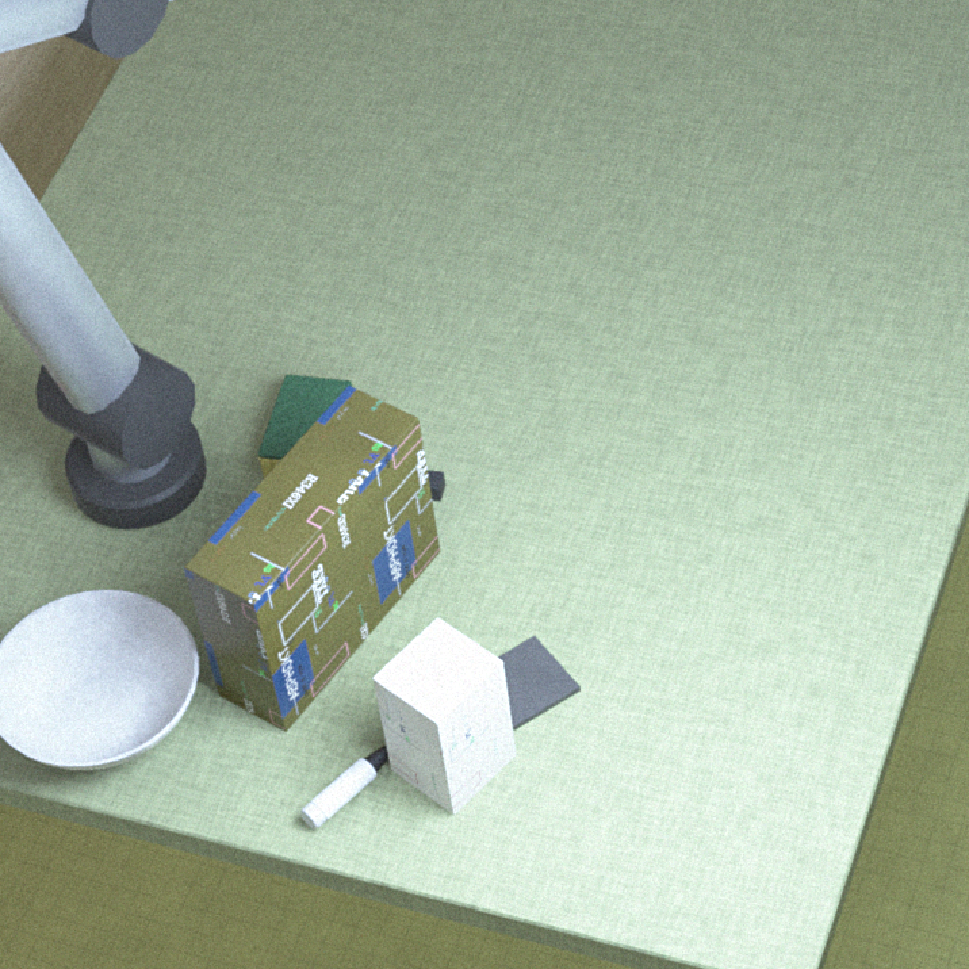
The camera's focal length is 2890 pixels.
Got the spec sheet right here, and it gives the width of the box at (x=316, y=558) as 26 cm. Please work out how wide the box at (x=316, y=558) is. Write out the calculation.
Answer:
Actual size = 26.0 cm (given)
No estimate is needed, so the answer is 26.0 cm.
